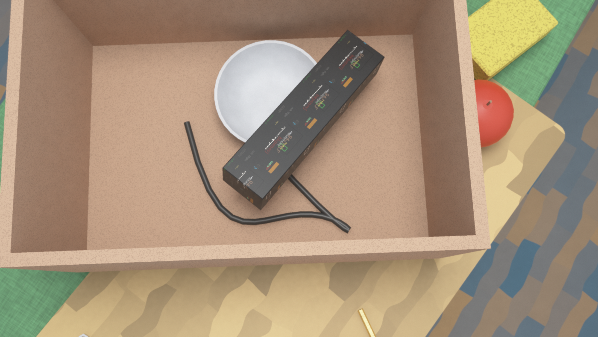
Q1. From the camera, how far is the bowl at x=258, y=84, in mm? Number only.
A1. 655

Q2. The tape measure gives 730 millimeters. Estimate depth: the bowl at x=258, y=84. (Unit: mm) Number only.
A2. 730

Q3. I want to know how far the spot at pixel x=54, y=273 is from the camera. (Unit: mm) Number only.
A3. 697

